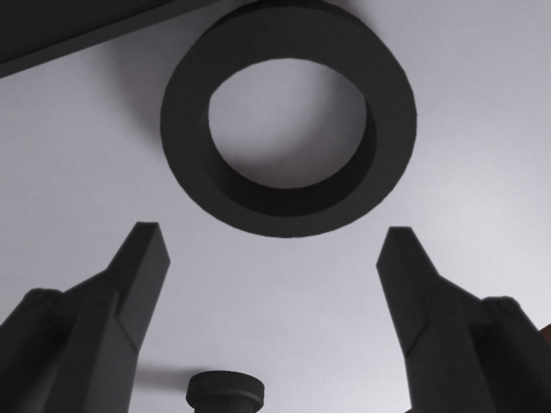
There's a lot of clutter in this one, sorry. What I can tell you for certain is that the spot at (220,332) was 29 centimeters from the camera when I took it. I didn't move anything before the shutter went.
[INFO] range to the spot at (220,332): 29 centimeters
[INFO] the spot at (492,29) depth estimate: 12.3 centimeters
